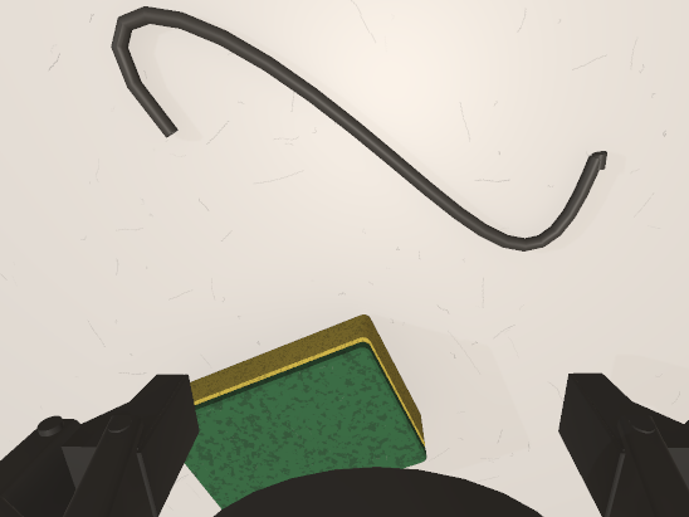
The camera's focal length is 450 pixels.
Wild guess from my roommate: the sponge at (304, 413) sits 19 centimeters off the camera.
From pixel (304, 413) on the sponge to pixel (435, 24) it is 15.6 centimeters.
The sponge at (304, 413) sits 18.9 centimeters from the camera.
